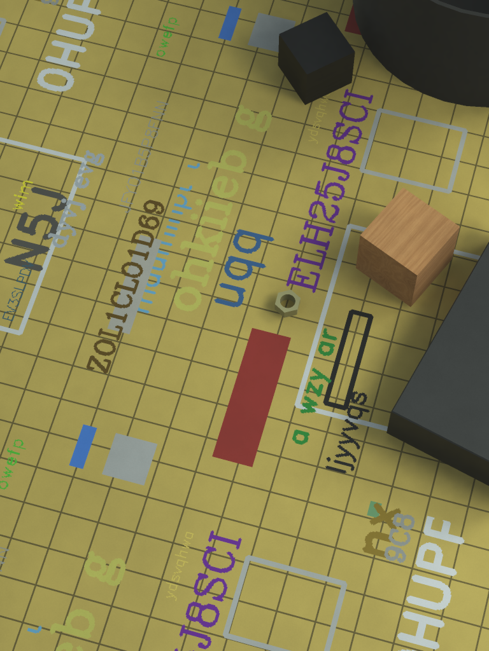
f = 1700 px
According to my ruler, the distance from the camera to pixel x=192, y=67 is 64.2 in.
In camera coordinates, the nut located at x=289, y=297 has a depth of 59.8 in.
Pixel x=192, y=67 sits 64.2 in from the camera.
